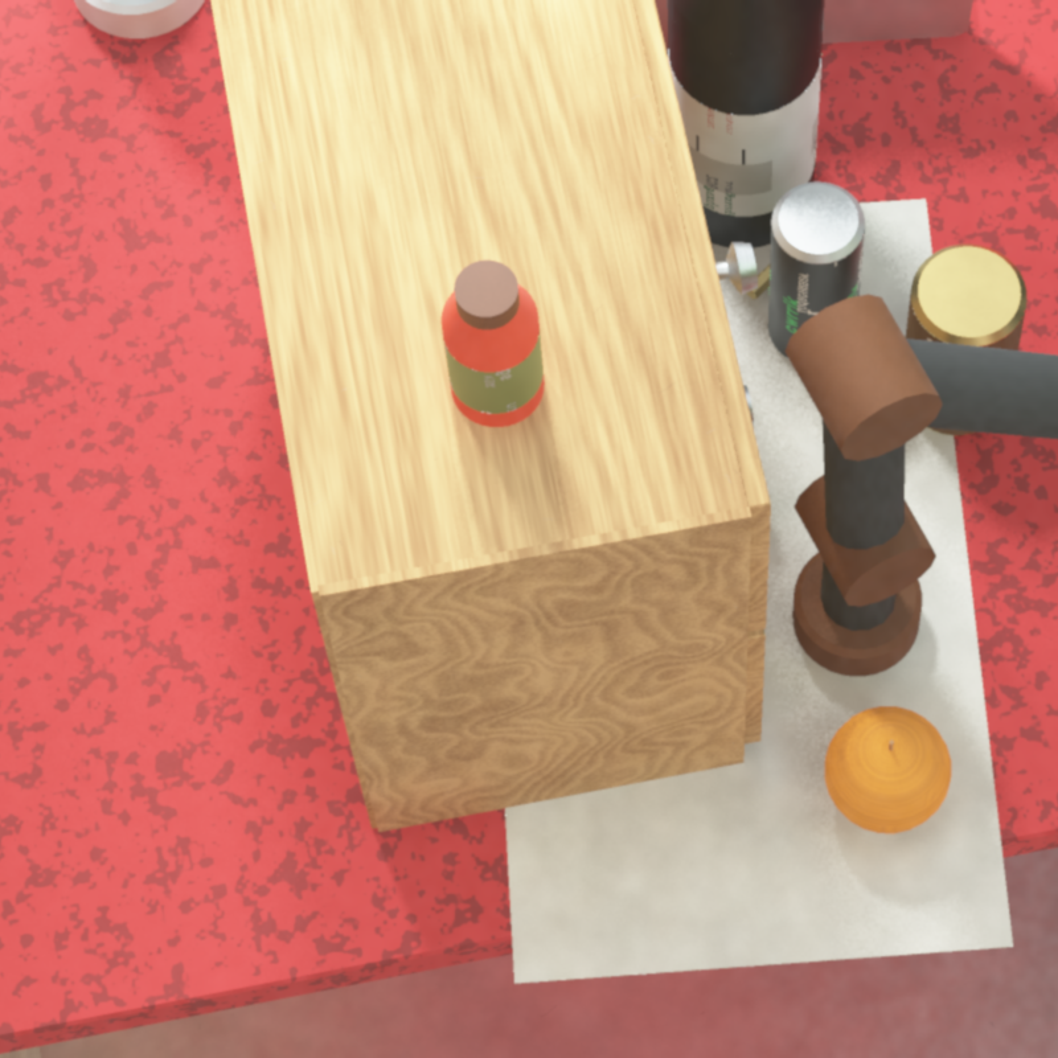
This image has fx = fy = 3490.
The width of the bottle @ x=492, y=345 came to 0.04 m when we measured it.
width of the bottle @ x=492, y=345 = 0.04 m
